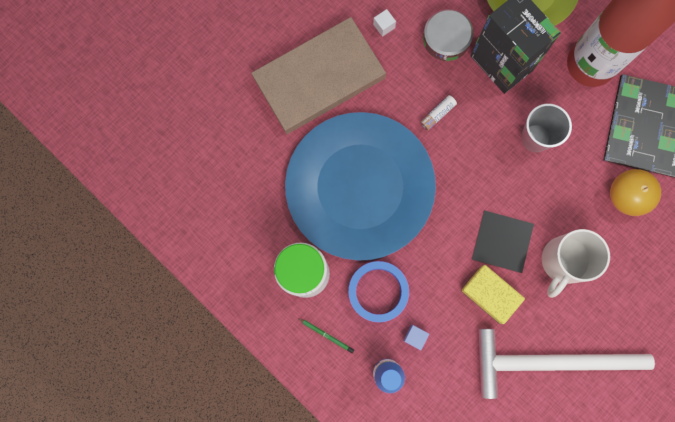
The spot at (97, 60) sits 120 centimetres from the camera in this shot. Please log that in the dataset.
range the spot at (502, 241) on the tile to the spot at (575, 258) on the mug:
12.4 centimetres
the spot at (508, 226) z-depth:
113.7 centimetres
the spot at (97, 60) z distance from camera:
120 centimetres
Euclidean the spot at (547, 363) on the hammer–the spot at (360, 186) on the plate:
42.1 centimetres
